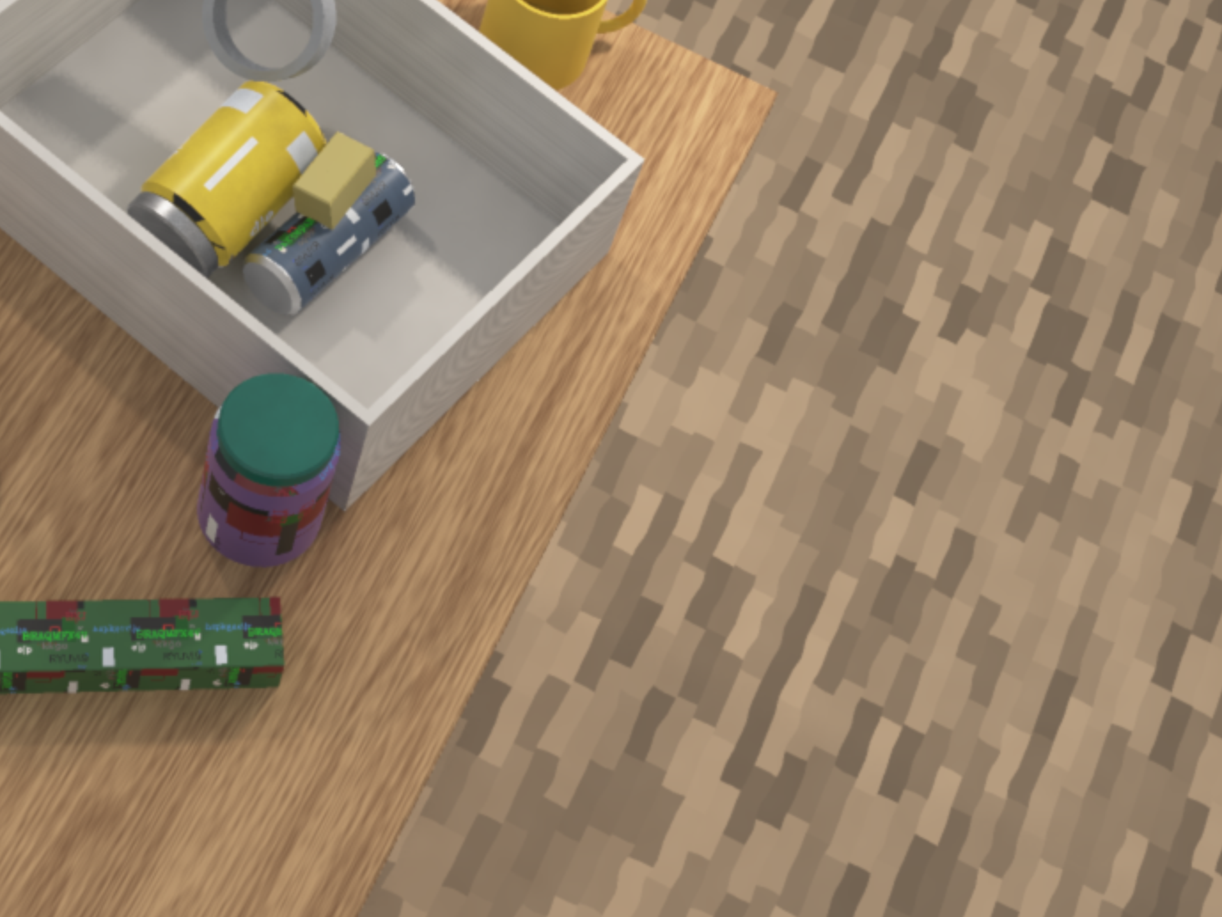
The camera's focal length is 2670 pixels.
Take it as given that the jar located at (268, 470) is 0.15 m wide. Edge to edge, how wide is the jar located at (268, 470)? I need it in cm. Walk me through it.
Actual size ≈ 15.0 cm (from the question)
There's nothing to calculate: the width is 15.0 cm.
